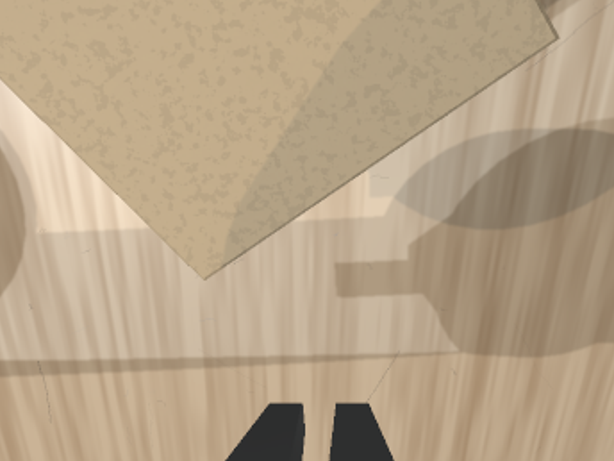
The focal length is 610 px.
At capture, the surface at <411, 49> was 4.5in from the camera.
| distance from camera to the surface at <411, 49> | 4.5in. |
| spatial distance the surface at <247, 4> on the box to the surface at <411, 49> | 1.2in. |
